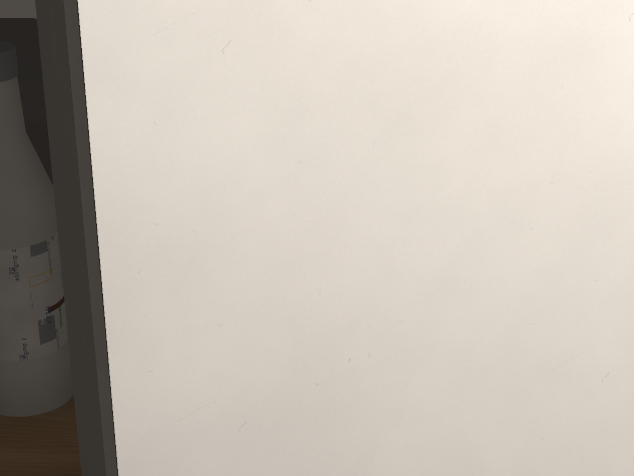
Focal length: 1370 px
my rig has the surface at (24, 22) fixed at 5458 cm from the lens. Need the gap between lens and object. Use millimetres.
That 5458 cm doesn't fit this picture. I'd estimate 5458 millimeters.
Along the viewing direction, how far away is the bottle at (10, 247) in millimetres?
821 millimeters, roughly.
